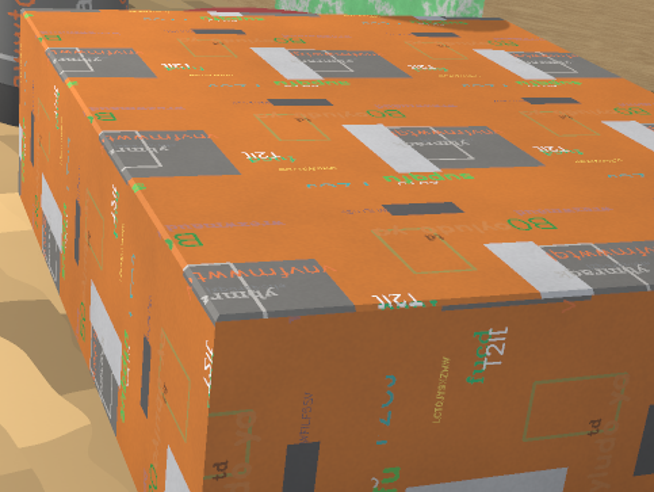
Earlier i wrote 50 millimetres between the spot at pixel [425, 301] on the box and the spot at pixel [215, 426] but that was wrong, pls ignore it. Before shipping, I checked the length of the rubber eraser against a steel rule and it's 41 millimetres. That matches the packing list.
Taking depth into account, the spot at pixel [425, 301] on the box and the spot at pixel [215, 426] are 39 millimetres apart.
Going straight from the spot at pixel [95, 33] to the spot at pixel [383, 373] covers 177 millimetres.
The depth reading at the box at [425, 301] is 199 millimetres.
